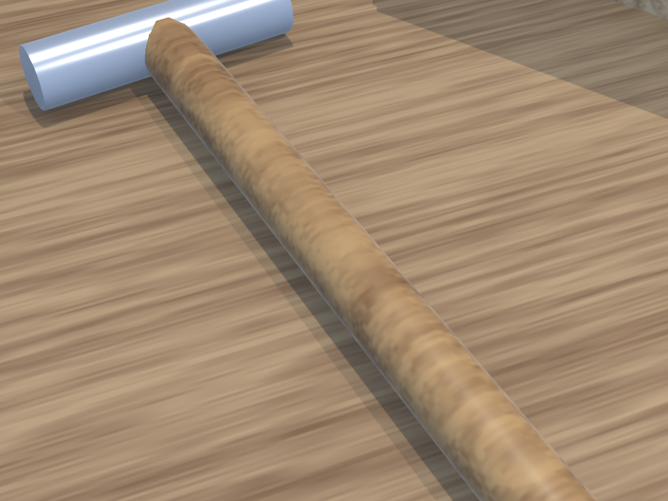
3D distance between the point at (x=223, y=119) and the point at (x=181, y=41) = 5 cm
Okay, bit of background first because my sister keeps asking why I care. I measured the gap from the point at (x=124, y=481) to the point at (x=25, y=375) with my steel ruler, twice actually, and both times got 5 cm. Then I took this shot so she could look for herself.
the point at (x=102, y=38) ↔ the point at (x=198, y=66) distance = 4 cm
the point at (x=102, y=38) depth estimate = 41 cm
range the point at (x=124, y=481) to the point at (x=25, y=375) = 5 cm
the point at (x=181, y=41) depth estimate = 41 cm
